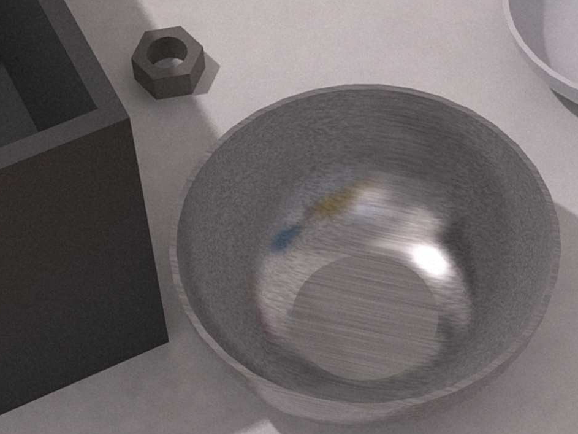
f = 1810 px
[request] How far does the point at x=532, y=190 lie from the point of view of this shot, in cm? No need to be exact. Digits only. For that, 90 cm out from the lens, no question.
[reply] 90
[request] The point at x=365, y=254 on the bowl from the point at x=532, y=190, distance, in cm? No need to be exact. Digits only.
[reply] 11
